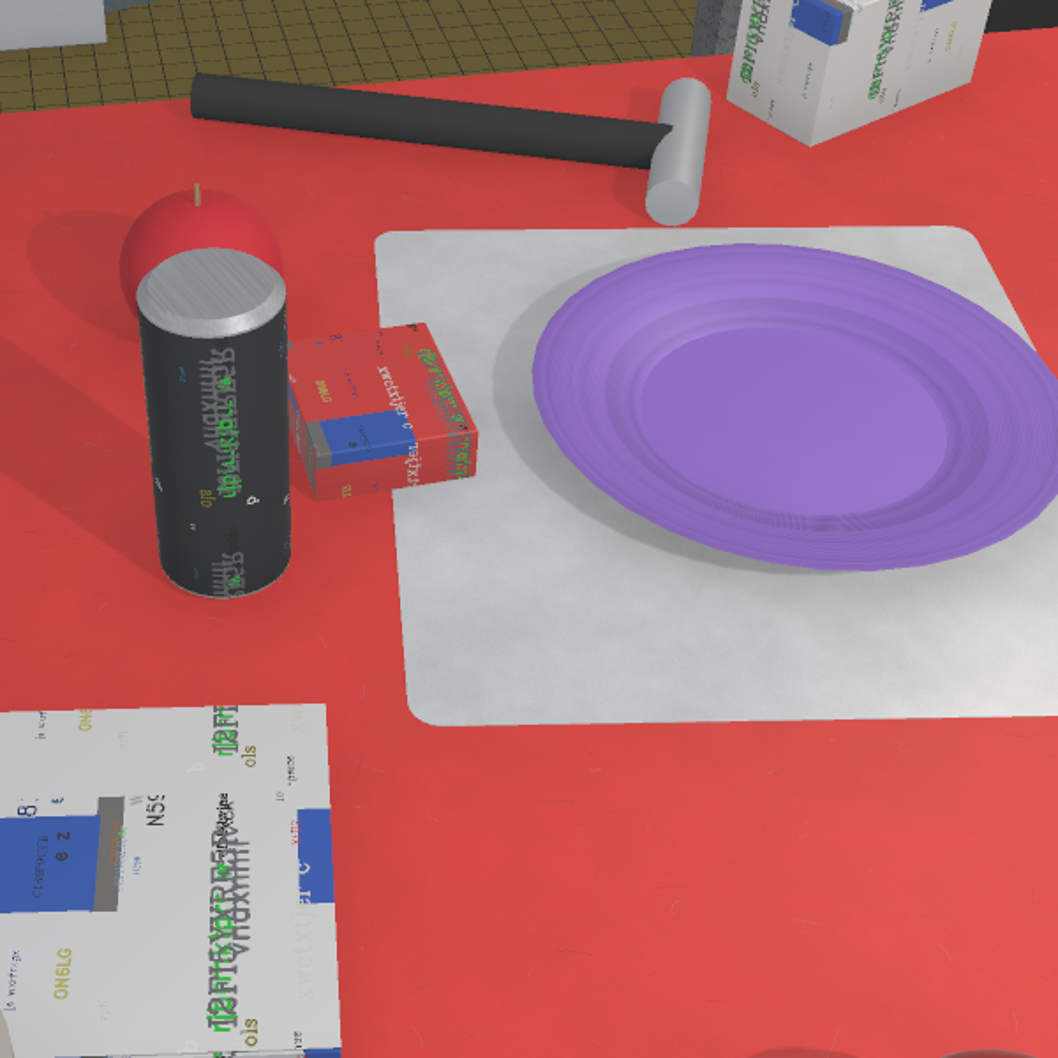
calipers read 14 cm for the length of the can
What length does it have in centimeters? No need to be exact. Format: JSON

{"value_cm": 14}

